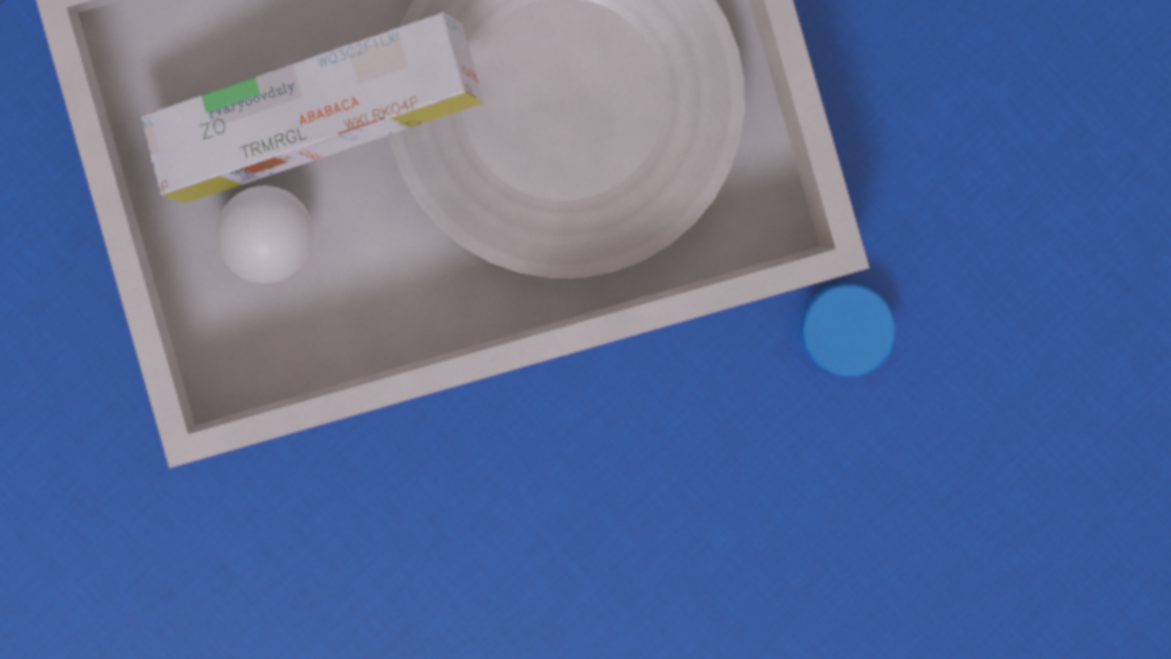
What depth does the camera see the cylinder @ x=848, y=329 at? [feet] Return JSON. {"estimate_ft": 6.5}
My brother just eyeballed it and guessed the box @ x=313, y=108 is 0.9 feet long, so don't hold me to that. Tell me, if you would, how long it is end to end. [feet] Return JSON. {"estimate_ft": 0.6}
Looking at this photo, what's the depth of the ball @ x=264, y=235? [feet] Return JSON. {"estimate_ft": 6.4}
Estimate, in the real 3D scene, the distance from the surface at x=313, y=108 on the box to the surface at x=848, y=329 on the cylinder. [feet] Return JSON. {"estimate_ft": 1}
